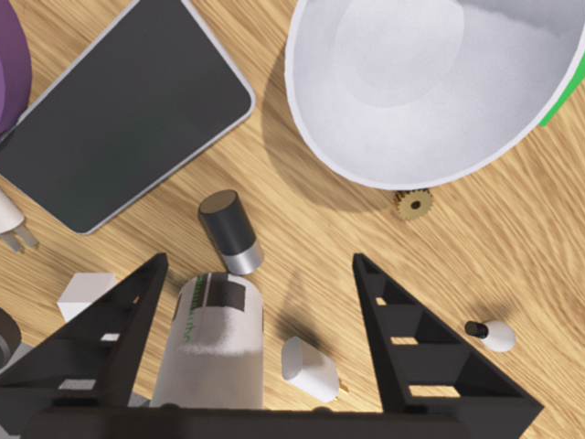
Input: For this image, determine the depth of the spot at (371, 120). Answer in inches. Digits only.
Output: 7.6
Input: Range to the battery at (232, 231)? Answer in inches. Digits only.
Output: 8.2
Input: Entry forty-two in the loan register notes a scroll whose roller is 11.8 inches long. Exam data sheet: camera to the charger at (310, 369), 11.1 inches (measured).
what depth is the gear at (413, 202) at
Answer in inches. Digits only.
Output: 9.2
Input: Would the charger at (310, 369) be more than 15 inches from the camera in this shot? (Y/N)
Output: N.
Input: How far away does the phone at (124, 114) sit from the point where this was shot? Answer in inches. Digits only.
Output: 7.1
